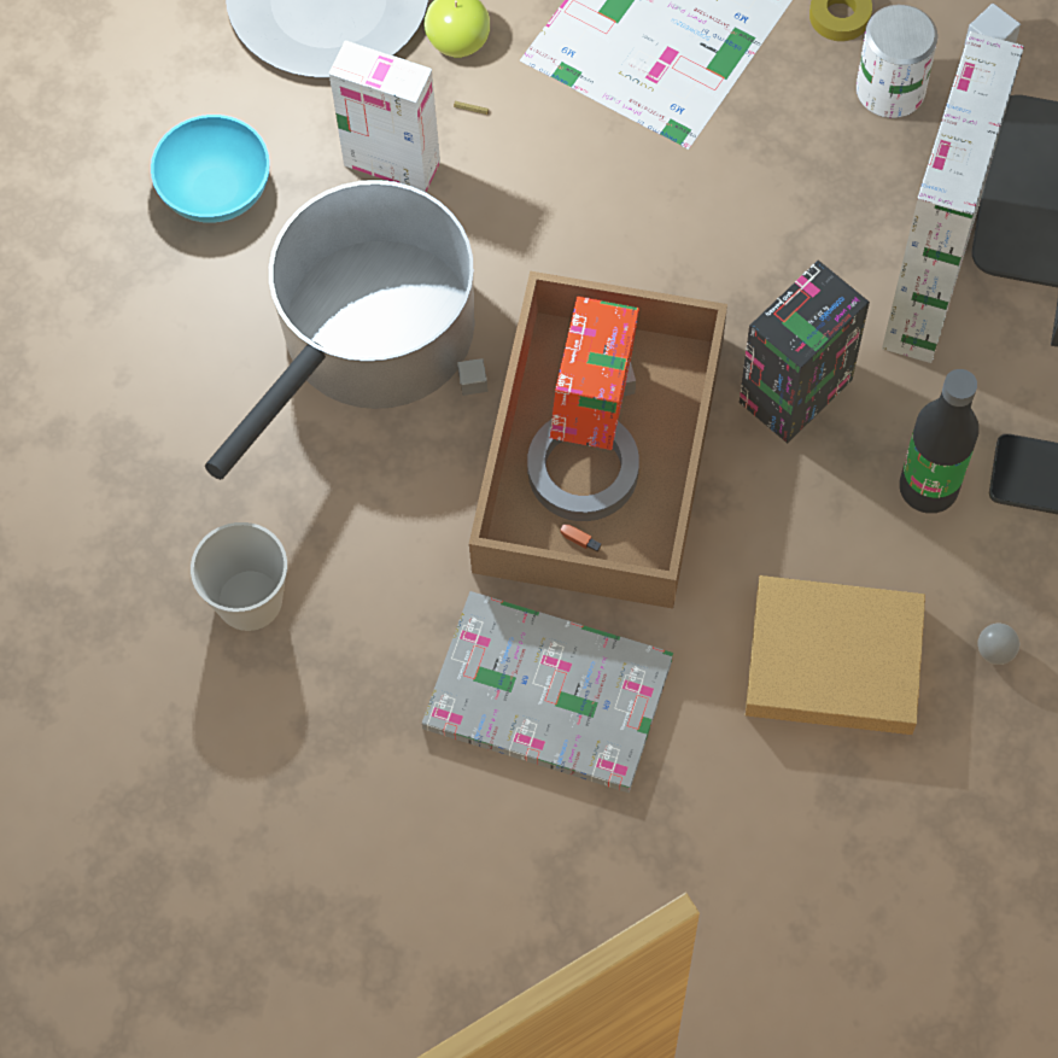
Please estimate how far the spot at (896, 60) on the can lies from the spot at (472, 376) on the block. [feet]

1.8 feet.

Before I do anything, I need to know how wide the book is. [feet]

0.5 feet.

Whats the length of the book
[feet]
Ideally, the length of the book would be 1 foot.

0.7 feet.

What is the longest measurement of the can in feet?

0.4 feet.

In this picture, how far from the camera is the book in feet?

8 feet.

